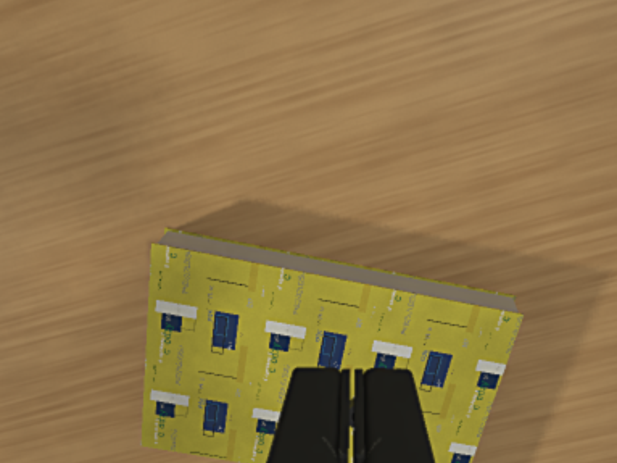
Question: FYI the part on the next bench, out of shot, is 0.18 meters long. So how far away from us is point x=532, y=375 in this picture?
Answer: Maybe 0.409 meters.

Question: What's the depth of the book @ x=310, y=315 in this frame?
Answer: Close to 0.382 meters.

